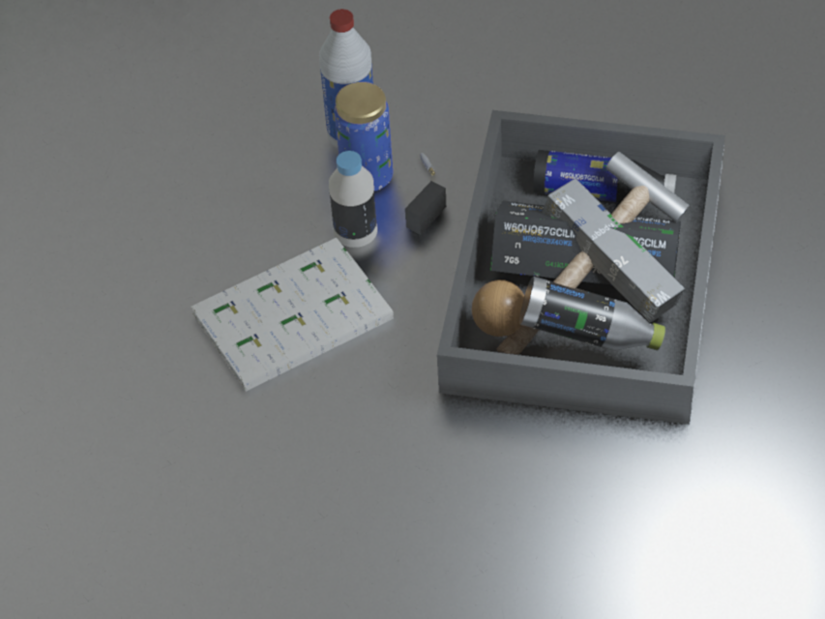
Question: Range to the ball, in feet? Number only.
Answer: 8.1

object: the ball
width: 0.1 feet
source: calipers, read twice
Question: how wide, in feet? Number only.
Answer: 0.1

